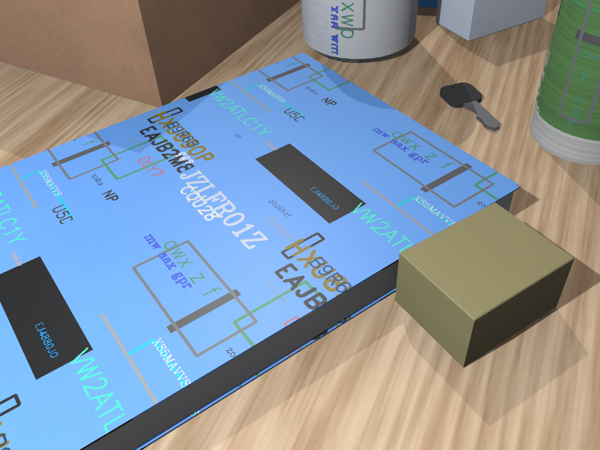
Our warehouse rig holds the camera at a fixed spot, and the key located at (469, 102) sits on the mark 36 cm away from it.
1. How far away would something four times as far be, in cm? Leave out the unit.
144
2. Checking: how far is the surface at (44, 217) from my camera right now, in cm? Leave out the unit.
27.4
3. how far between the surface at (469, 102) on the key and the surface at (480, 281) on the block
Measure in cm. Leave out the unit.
16.9
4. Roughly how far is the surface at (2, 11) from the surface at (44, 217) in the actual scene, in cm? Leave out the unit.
19.5
